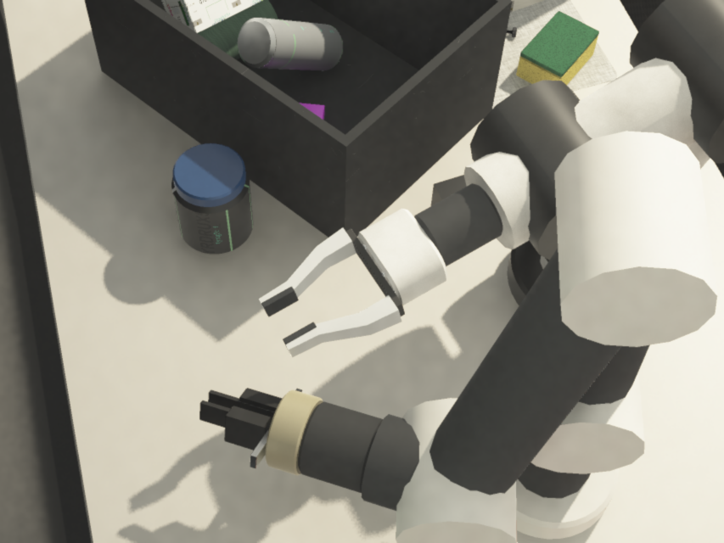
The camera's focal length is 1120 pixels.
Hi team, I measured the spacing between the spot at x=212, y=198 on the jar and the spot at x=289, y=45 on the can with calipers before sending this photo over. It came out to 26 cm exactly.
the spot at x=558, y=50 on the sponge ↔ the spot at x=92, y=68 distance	65.7 cm.
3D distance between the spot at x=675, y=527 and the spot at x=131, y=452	61.4 cm.
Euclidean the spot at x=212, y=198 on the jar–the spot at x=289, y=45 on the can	26 cm.
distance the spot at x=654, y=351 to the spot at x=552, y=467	32.8 cm.
